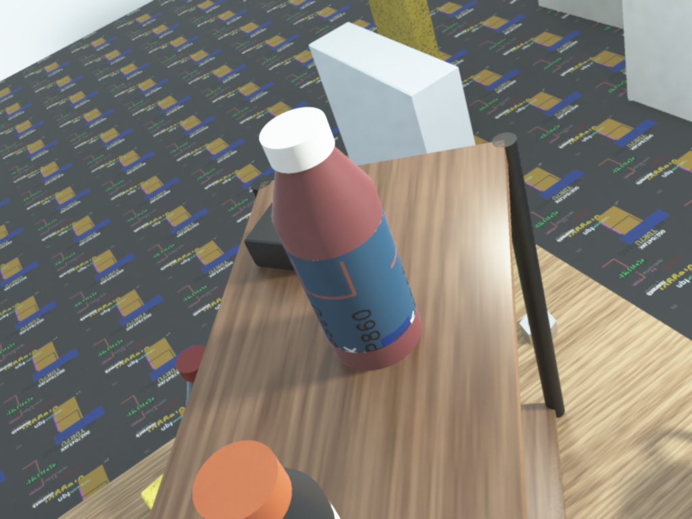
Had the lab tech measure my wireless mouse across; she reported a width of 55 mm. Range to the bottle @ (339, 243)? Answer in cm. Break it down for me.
Real size ≈ 4.8 cm
Edge pixels: (289, 257), (386, 220)
Size in pixels = √((386 − 289)² + (257 − 220)²) = 104 px
Focal length ≈ 740 px
Depth = focal length × real size ÷ size in pixels = 740 × 4.8 ÷ 104 = 34.2 cm
